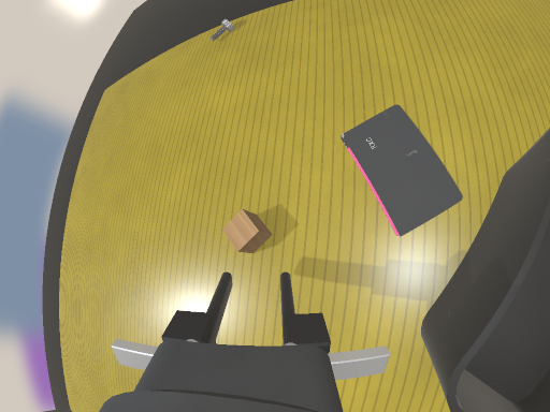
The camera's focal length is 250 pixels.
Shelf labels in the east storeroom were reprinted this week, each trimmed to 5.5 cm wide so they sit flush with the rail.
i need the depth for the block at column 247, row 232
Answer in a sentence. The depth is 17.3 cm.
